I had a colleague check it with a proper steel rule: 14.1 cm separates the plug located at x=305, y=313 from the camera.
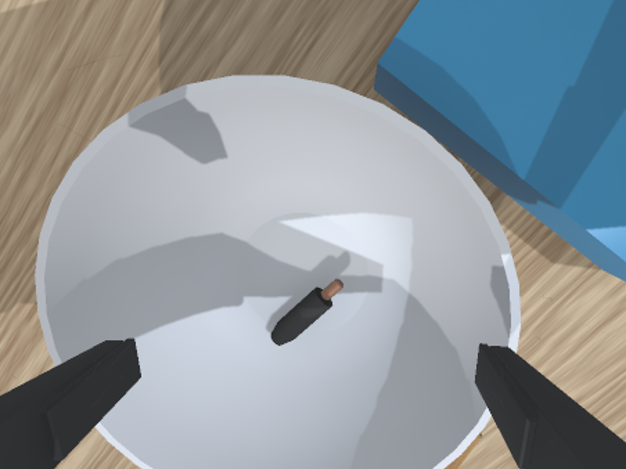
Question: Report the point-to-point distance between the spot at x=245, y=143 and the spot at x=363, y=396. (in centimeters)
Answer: 11.1

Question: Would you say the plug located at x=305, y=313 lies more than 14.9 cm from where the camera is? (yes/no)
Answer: no

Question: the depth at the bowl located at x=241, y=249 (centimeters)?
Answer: 15

